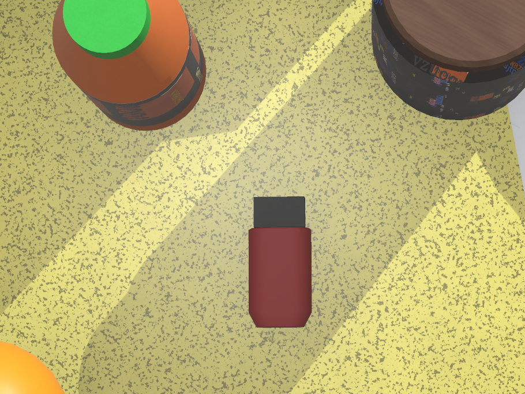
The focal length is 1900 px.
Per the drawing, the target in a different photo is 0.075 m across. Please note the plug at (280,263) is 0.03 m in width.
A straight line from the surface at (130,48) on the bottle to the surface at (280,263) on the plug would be 0.161 m long.
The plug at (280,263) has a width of 0.03 m.
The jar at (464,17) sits 0.801 m from the camera.
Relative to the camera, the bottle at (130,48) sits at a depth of 0.798 m.
